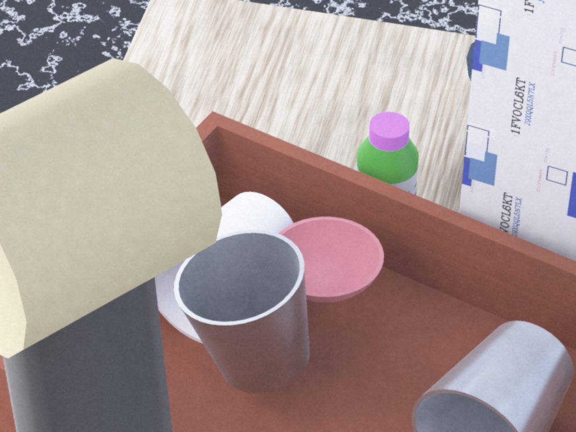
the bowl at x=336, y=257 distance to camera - 5.2 ft
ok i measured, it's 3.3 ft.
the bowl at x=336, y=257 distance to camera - 3.3 ft
